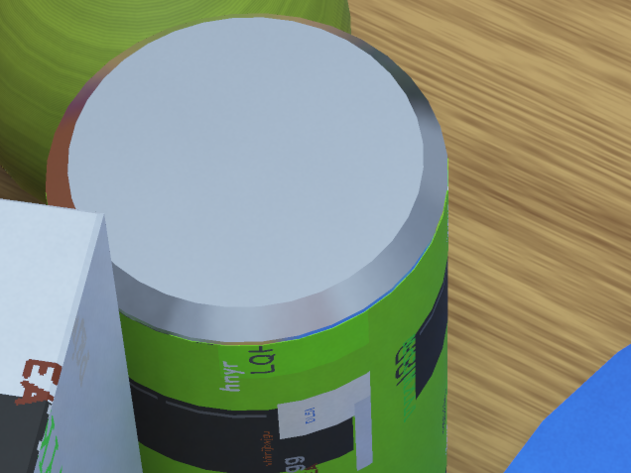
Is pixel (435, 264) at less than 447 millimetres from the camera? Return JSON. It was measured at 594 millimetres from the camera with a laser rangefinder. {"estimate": false}
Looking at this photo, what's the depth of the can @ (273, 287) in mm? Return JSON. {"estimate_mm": 574}
